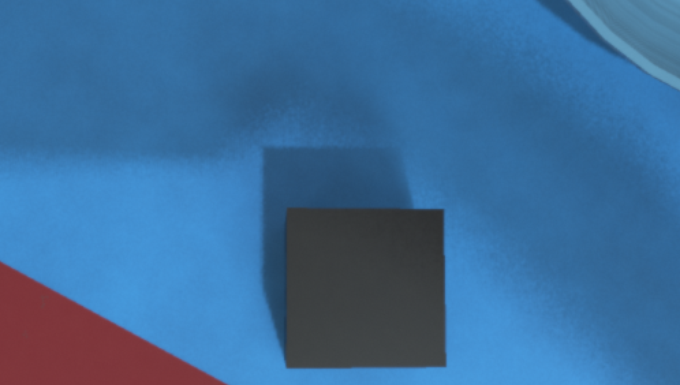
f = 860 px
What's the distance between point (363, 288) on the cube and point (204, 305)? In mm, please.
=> 63 millimetres
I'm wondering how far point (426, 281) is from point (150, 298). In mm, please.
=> 90 millimetres
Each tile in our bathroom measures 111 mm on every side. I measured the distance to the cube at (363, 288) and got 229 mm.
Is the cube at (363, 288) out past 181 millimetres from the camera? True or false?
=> True
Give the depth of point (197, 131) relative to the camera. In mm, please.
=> 274 millimetres
